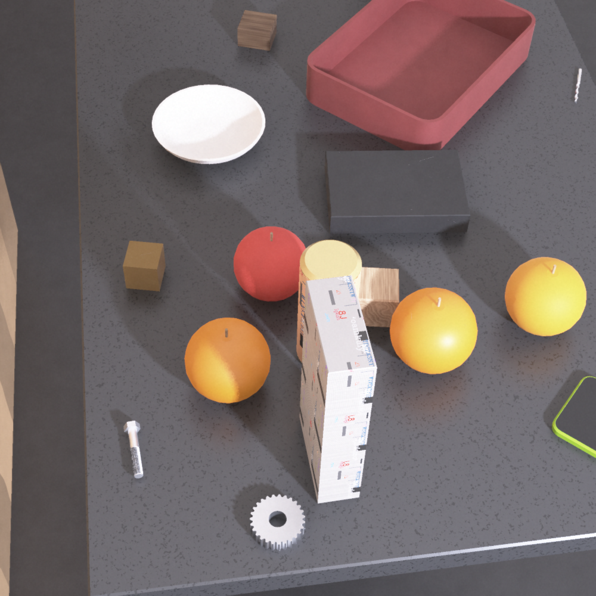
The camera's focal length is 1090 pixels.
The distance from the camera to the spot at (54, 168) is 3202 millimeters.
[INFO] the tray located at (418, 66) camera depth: 1649 millimeters
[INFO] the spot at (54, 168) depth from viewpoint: 3202 millimeters
